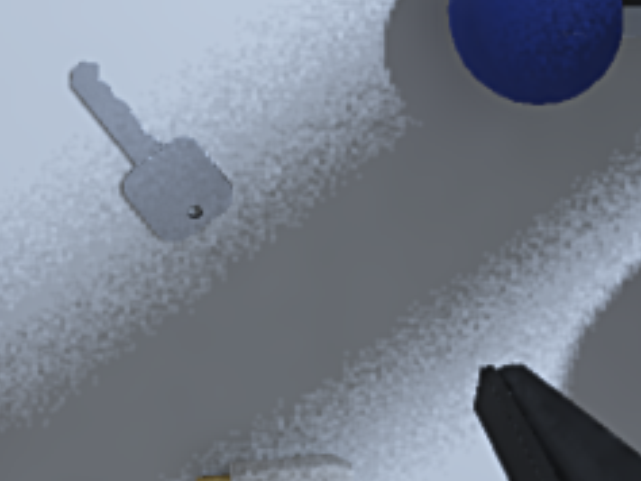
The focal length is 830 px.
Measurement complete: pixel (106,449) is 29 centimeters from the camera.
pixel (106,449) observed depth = 29 centimeters
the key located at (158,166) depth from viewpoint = 25 centimeters
